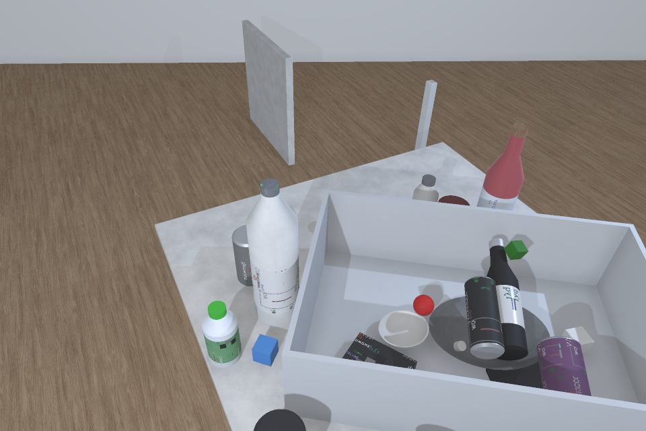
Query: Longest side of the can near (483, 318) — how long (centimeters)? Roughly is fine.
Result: 14 cm
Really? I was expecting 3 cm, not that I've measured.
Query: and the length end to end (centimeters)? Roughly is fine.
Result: 14 cm
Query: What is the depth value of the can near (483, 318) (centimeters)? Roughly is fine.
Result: 79 cm
